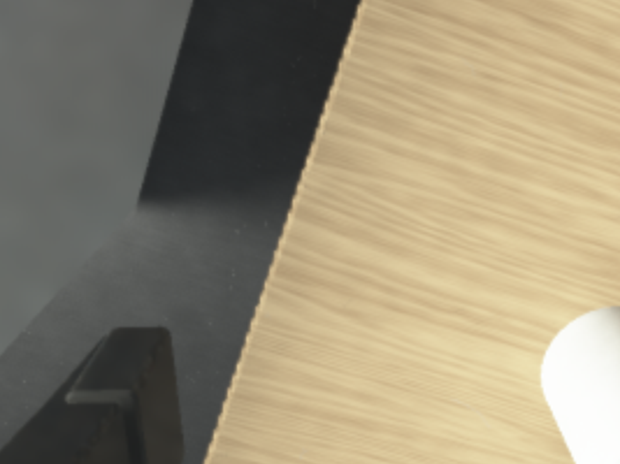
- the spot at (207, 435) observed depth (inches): 43.7
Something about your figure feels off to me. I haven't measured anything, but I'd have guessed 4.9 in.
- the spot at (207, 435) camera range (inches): 43.7
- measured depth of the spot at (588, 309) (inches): 11.6
